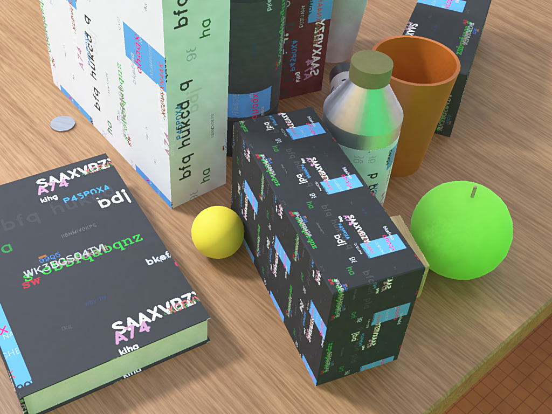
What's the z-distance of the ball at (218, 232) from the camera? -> 548 millimetres.
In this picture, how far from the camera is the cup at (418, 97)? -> 584 millimetres.
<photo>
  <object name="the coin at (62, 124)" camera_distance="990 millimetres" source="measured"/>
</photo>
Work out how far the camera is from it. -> 990 millimetres.
